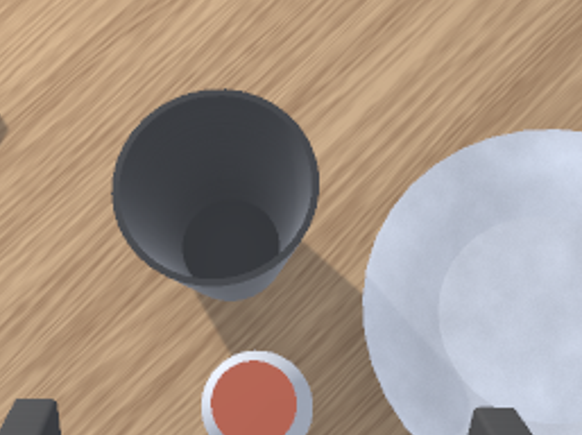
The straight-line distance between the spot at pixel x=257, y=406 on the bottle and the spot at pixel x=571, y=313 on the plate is 19 cm.
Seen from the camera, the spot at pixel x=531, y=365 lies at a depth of 31.5 cm.
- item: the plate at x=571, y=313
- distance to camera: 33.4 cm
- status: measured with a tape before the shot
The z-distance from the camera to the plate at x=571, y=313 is 33.4 cm.
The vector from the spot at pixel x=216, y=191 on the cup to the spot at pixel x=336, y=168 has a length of 7 cm.
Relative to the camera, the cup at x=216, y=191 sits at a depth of 34 cm.
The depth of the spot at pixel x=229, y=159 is 31.4 cm.
